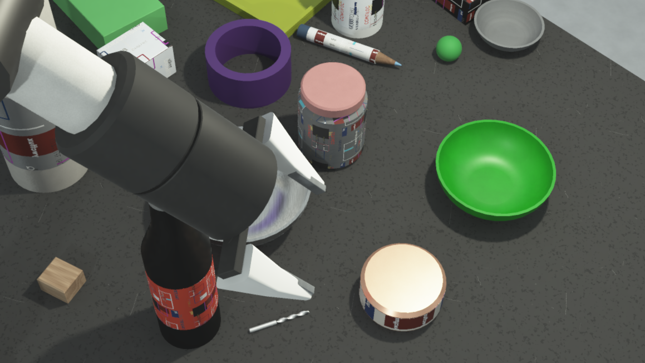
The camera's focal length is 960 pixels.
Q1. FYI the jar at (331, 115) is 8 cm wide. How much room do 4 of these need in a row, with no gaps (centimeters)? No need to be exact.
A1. 32 cm

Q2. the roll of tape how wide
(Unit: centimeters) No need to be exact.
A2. 11 cm

